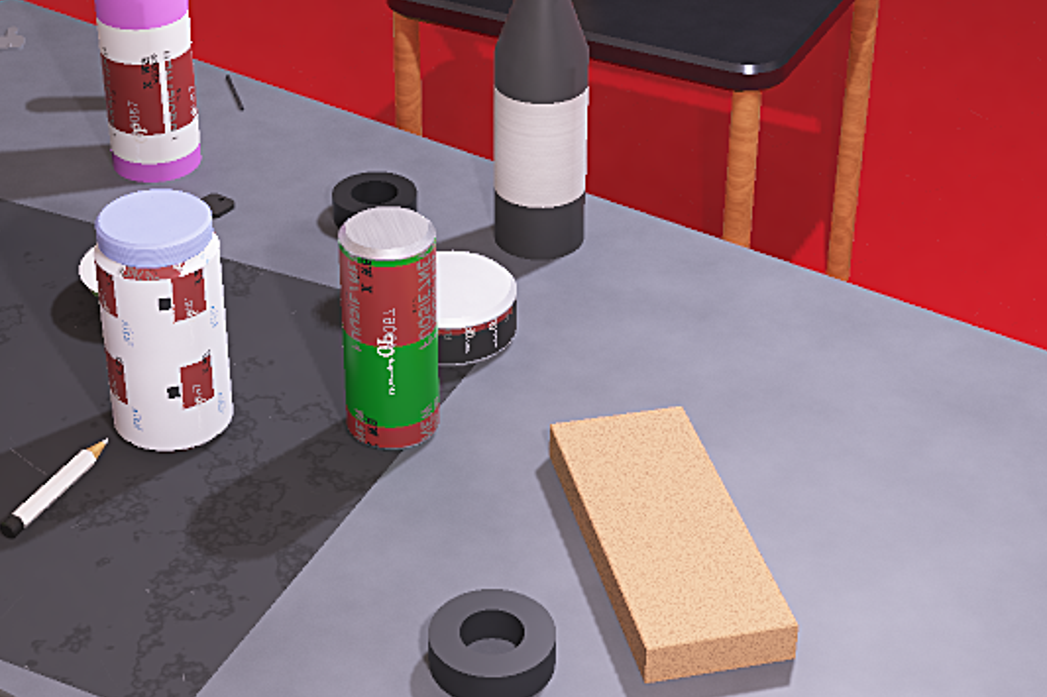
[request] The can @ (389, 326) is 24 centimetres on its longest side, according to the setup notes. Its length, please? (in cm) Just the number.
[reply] 24
